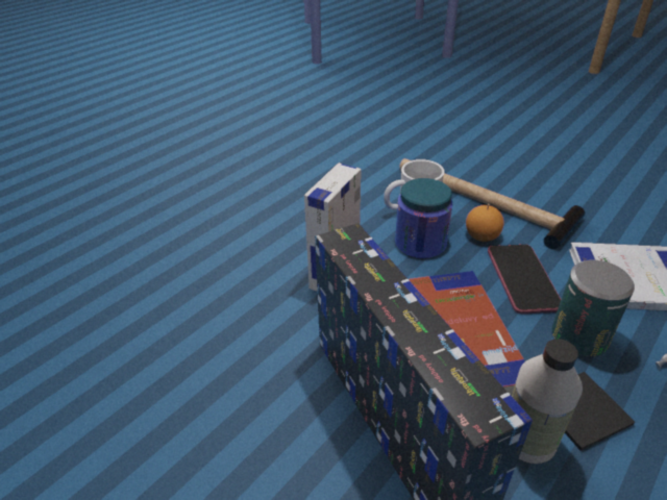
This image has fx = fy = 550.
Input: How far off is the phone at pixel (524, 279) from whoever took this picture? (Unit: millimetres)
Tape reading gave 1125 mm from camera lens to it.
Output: 1125
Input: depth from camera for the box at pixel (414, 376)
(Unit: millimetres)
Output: 654
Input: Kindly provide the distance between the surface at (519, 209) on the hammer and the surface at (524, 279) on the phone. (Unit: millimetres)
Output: 234
